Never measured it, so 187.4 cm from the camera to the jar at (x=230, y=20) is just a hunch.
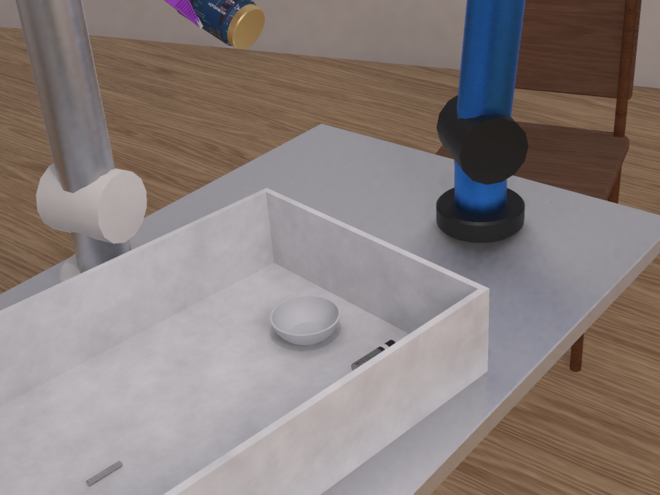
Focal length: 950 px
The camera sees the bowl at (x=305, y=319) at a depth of 125.8 cm.
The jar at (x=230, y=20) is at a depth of 144.2 cm.
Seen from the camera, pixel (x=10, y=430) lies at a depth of 111.6 cm.
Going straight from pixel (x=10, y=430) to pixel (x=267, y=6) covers 354.4 cm.
